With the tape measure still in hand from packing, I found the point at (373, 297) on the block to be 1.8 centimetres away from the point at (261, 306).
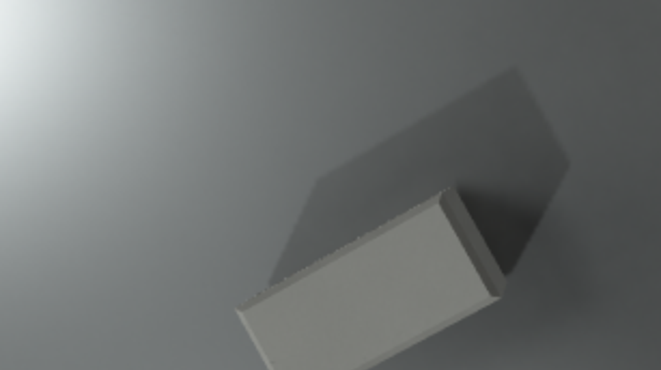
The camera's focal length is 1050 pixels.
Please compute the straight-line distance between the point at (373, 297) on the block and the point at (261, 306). 1.8 centimetres.
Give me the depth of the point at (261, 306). Around 16.6 centimetres.
